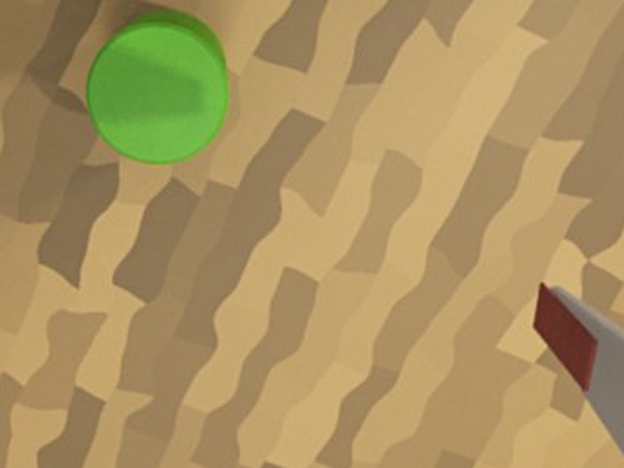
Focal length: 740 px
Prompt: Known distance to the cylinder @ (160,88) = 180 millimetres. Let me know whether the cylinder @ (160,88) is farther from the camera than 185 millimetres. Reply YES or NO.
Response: NO

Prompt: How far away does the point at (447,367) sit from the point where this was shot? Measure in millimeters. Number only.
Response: 274

